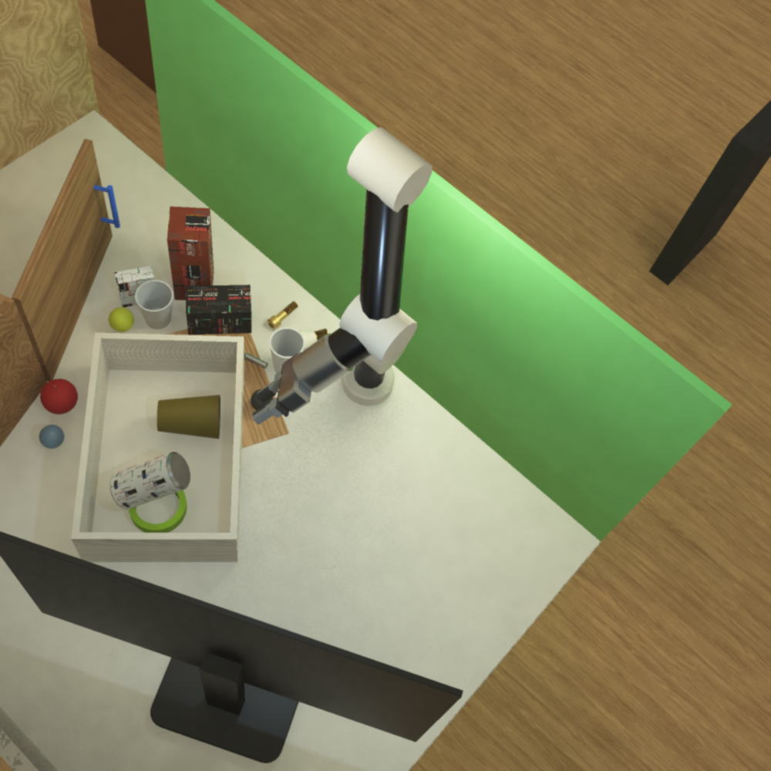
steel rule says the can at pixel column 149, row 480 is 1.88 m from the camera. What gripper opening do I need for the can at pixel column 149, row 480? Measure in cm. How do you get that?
Distance ~ 188.0 cm (your figure)
Edges: (143, 462), (156, 499)
Apparent size = sqrt((156 - 143)**2 + (499 - 462)**2) = 39 px
Focal length ~ 980 px
Real size = distance * apparent size / focal length = 188.0 * 39 / 980 = 7.5 cm
